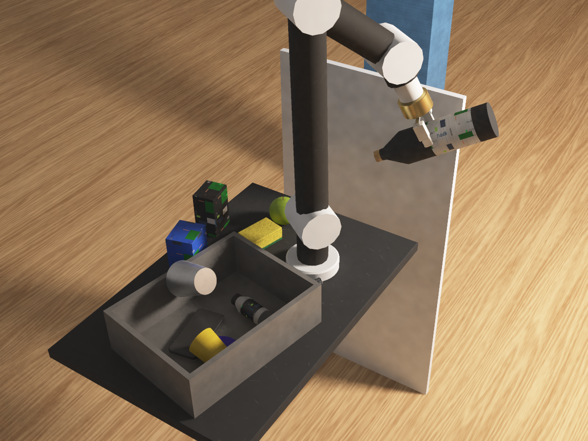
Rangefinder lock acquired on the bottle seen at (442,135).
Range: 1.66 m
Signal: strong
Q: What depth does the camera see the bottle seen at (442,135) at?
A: 1.66 m.
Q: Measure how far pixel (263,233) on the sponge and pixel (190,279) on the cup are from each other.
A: About 0.32 m.
